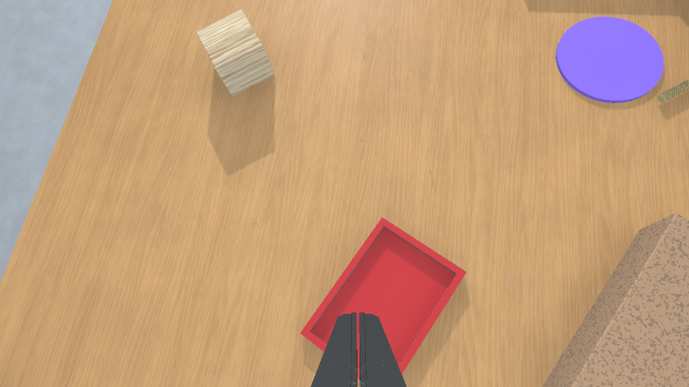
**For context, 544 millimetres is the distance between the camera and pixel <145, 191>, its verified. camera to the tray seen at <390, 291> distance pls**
Depth: 472 millimetres.

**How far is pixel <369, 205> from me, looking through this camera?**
The depth is 510 millimetres.

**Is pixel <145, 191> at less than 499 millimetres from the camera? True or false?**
false

